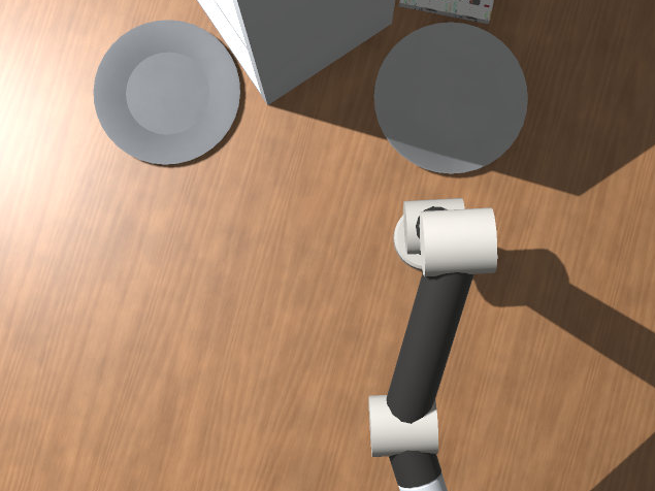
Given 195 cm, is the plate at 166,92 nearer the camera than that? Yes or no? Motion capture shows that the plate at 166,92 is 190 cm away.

Yes.

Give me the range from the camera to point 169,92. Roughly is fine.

Roughly 190 cm.

